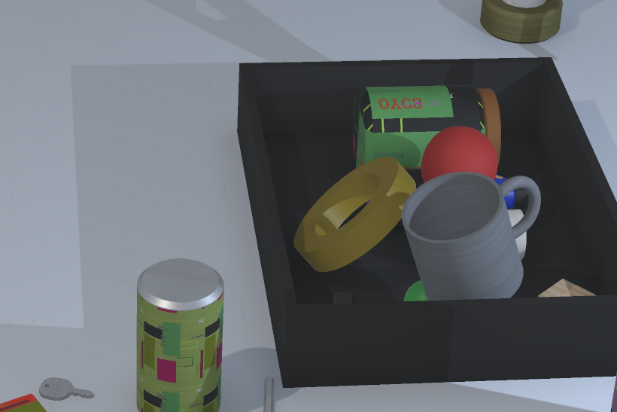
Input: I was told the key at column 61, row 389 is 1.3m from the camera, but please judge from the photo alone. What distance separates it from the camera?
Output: ~1.63m
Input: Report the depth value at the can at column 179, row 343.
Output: ~1.55m
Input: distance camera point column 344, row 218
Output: ~1.81m
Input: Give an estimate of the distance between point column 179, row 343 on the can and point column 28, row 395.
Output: ~0.13m
